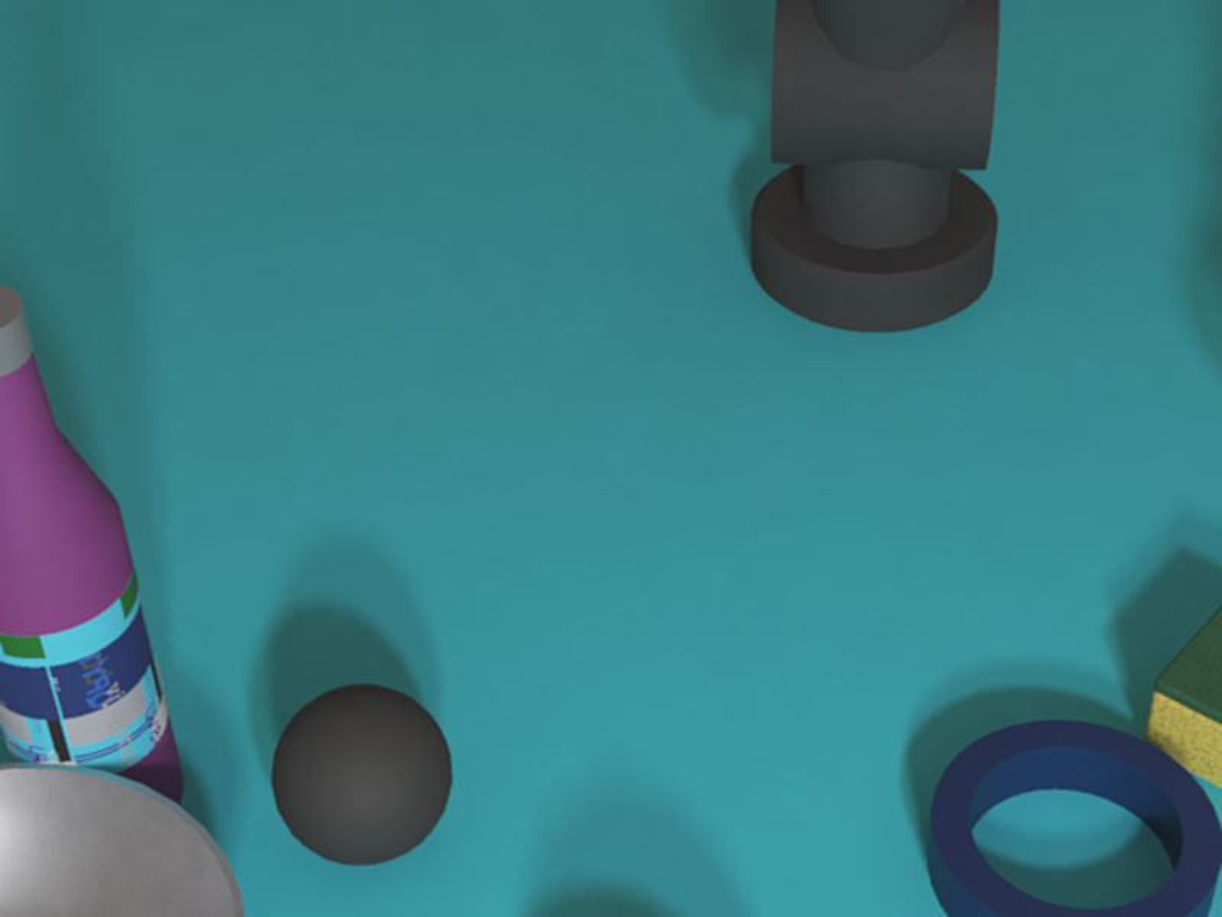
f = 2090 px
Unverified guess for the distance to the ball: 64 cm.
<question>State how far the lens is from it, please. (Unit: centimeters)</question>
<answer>74.2</answer>
